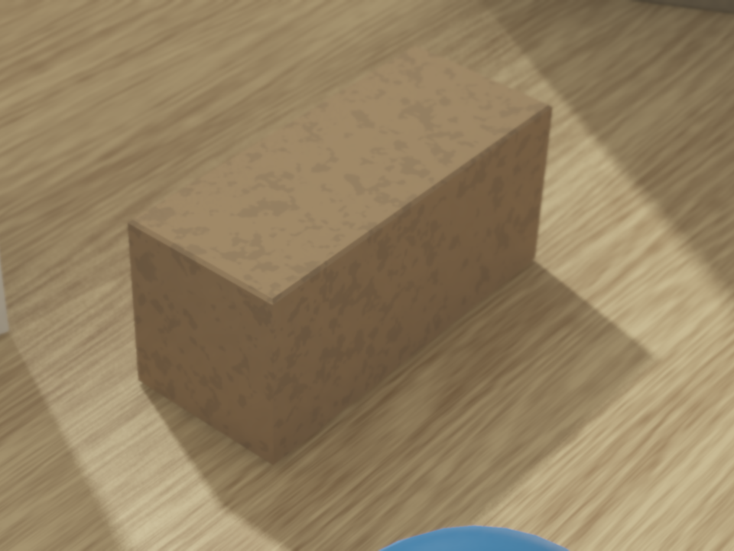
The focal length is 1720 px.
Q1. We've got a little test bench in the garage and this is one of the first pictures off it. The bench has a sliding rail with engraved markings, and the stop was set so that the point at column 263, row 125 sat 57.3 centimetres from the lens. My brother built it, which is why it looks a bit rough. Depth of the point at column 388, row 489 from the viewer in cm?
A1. Roughly 44.2 cm.

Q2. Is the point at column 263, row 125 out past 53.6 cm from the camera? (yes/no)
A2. Yes.

